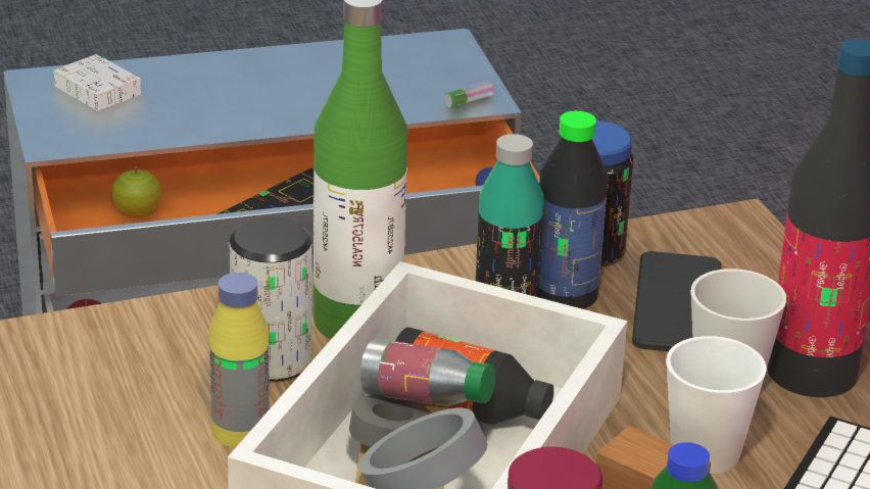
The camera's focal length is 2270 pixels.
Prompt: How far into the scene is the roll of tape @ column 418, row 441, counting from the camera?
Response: 1.71 metres

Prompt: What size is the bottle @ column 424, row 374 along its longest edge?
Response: 0.1 metres

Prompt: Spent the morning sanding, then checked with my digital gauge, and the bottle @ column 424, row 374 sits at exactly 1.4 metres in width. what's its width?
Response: 1.4 metres can't be right. It looks like about 0.04 metres.

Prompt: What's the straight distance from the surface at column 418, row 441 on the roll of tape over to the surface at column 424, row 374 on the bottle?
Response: 0.05 metres

